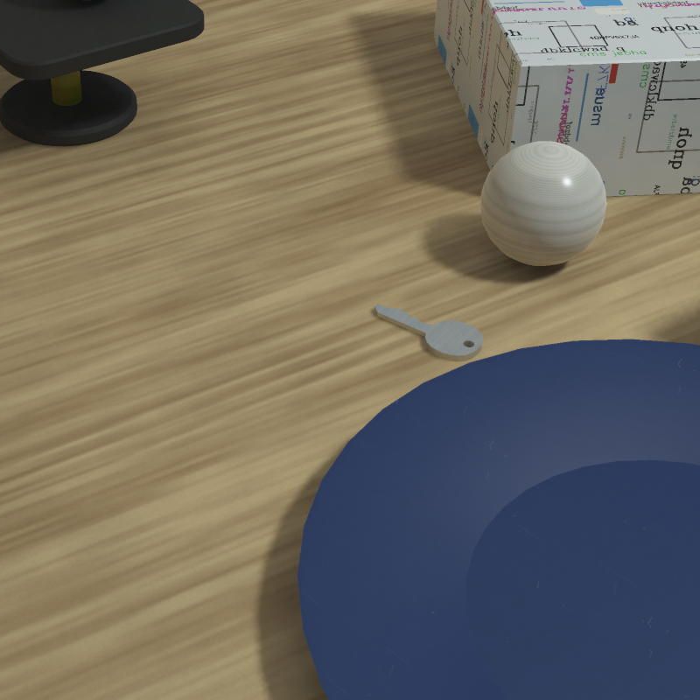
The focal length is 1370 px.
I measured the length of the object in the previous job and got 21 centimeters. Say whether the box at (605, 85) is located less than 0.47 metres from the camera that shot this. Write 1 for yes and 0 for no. 0
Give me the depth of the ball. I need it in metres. The ball has a depth from the camera of 0.519 metres.
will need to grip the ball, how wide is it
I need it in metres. In reality, the ball is 0.047 metres wide.
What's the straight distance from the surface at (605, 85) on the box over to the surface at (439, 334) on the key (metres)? Going straight from the surface at (605, 85) on the box to the surface at (439, 334) on the key covers 0.135 metres.
